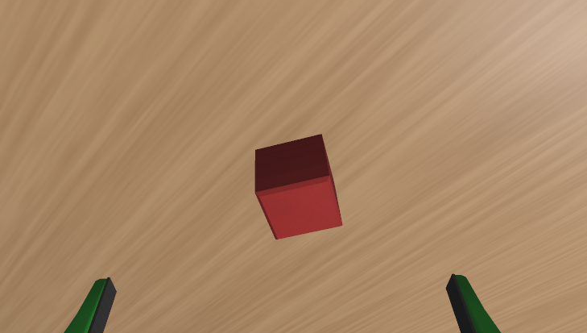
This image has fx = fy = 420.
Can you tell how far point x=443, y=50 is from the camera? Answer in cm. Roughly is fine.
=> 15
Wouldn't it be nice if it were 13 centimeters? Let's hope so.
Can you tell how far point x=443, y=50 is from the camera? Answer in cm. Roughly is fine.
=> 15
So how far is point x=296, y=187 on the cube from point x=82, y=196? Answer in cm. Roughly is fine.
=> 10
